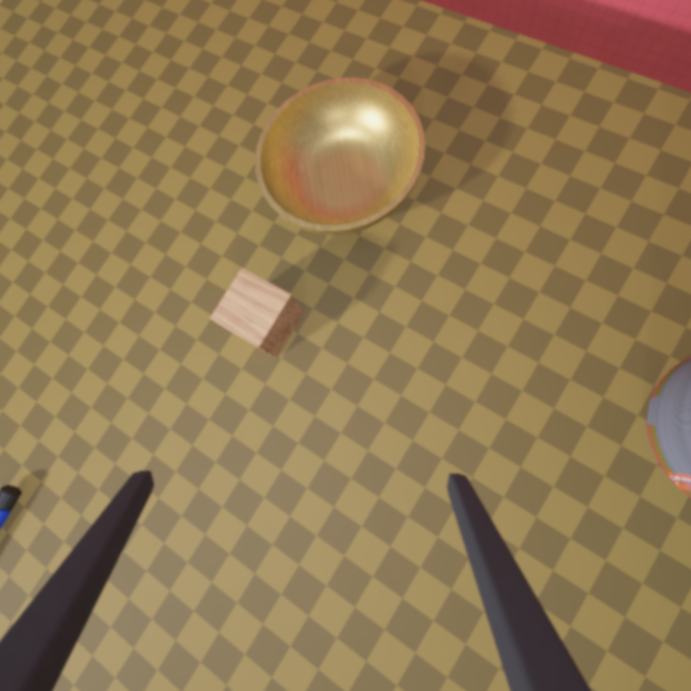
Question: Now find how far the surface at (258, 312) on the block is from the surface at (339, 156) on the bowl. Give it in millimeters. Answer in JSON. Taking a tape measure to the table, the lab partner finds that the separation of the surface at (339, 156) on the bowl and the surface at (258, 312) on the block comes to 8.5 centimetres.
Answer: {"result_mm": 85}

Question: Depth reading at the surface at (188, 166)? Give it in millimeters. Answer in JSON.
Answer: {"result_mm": 208}

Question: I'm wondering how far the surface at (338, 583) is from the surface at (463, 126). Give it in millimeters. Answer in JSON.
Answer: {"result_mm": 197}

